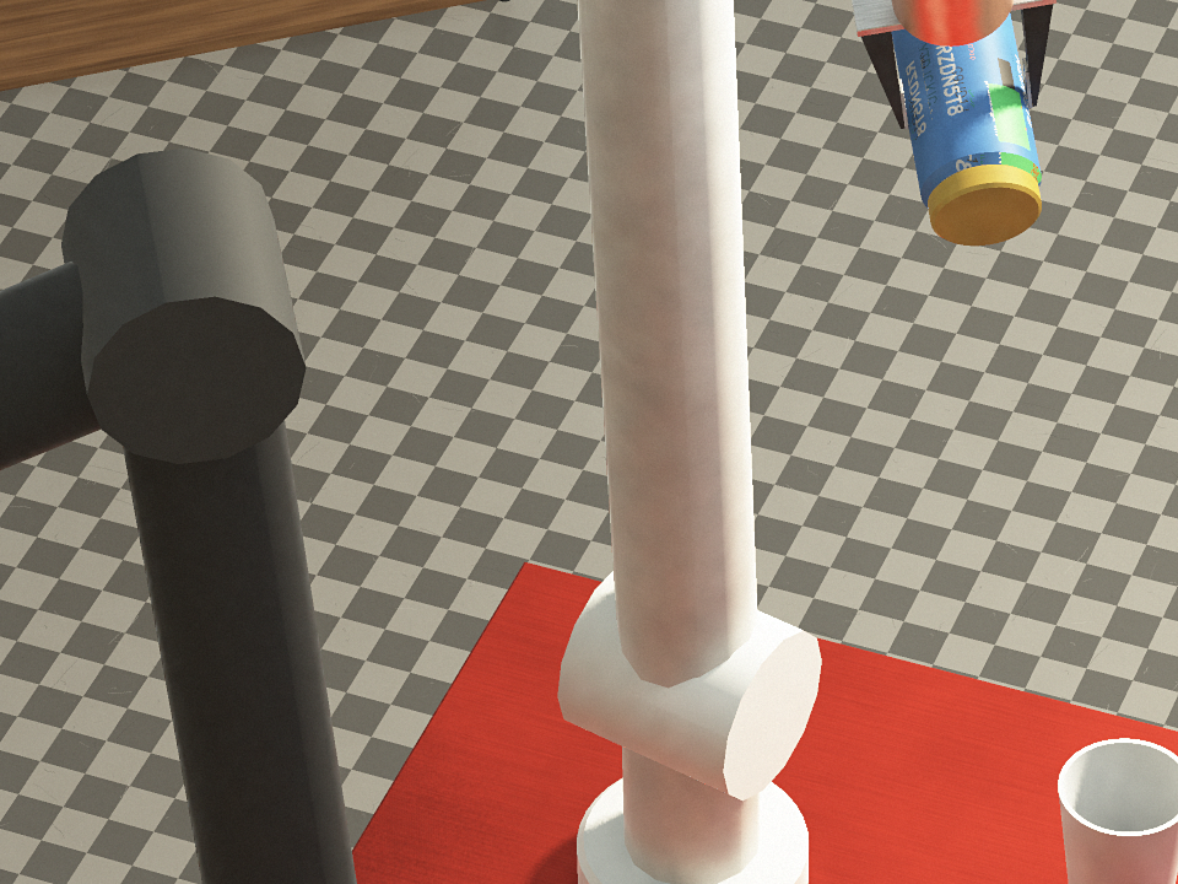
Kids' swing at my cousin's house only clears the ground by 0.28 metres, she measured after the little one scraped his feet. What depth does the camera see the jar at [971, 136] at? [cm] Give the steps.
Real span ≈ 6.5 cm
Edge pixels: (912, 143), (1029, 122)
Span in the image = √((1029 - 912)² + (143 - 122)²) = 119 px
Focal length ≈ 5860 px
Distance = focal length · real span / span in the image = 5860 · 6.5 / 119 = 320.1 cm
